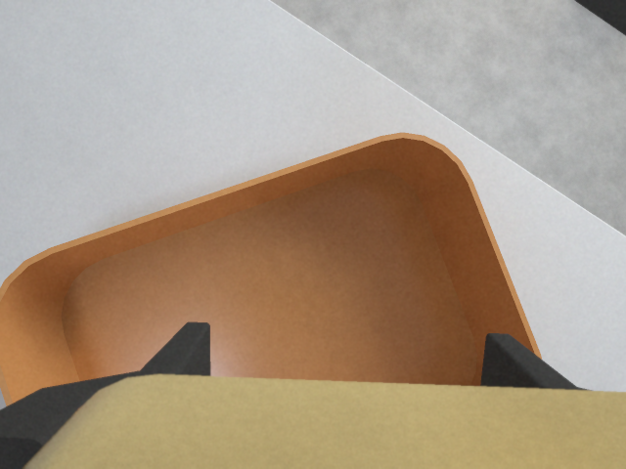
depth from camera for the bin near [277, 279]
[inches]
11.1
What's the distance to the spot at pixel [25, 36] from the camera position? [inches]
11
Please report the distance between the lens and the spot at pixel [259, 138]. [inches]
11.5
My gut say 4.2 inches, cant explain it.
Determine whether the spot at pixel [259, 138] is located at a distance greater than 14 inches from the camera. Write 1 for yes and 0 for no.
0
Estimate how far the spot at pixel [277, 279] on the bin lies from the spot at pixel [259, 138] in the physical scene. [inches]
3.8
